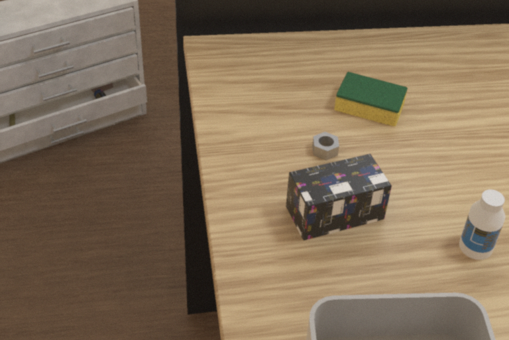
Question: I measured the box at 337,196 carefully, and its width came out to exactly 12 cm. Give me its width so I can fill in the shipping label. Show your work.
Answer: Physical size ≈ 12.0 cm, as given
Answer: 12.0 cm
